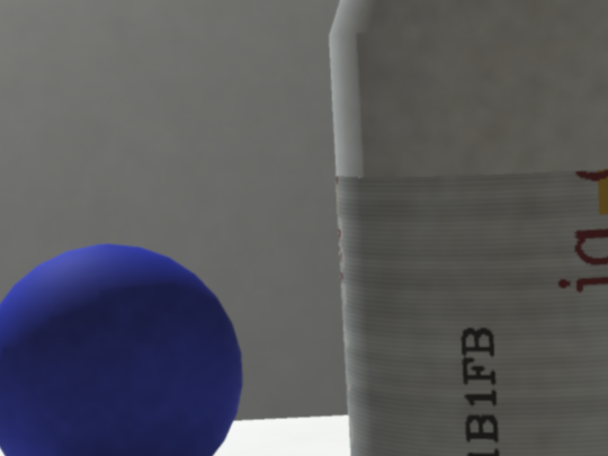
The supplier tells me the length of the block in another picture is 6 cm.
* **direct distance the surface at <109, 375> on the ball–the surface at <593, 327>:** 32 cm.
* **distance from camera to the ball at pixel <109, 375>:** 53.4 cm.
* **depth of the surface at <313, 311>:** 338.5 cm.
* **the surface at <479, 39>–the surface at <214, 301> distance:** 34 cm.
